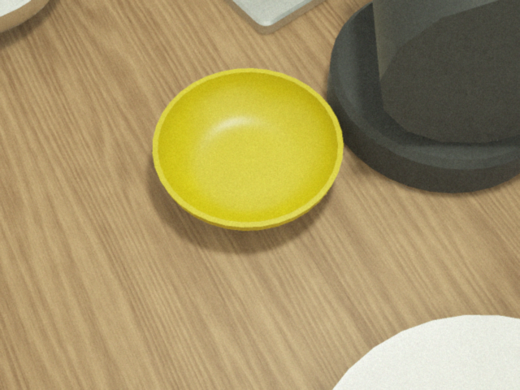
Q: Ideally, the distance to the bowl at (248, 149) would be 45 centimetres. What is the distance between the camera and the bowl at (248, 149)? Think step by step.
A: Actual size ≈ 10.9 cm
Edges: (153, 149), (342, 149)
Size in pixels = 342 - 153 = 189 px
Focal length ≈ 680 px
Depth = focal length · actual size / size in pixels = 680 · 10.9 / 189 = 39.2 cm
